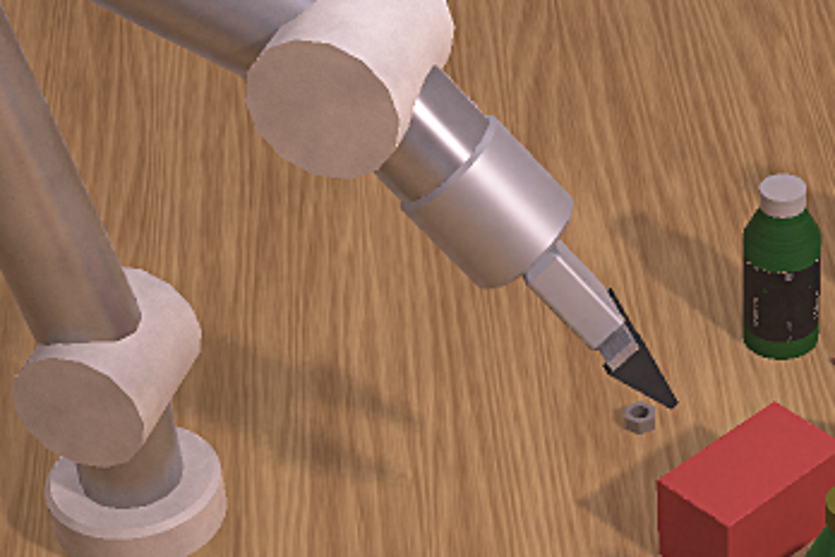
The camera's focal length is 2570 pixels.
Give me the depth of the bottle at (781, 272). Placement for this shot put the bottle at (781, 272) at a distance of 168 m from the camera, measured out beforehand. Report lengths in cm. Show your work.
168 m can't be right, so I'll go by the picture.
True span ≈ 12.7 cm
Opposite edges: (782, 174), (782, 358)
Span in the image = 358 − 174 = 184 px
Depth = focal length × true span ÷ span in the image = 2570 × 12.7 ÷ 184 = 177.4 cm
